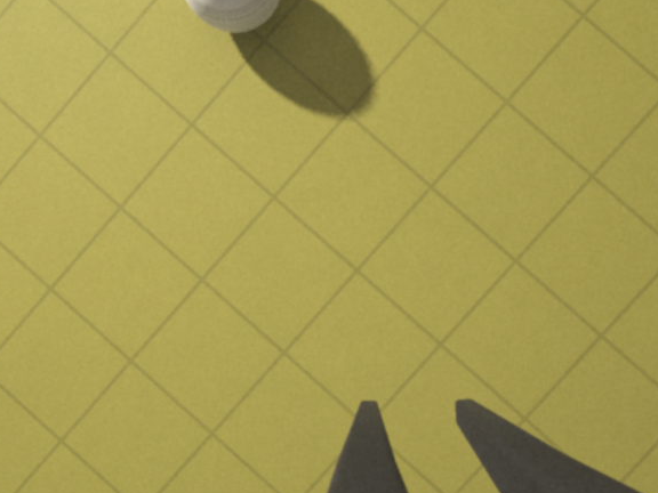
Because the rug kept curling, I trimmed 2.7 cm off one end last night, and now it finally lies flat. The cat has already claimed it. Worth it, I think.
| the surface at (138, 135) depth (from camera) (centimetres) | 23.6 |
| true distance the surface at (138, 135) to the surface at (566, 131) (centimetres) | 19.6 |
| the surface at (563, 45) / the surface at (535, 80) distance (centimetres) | 2 |
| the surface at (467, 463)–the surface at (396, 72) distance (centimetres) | 18.3 |
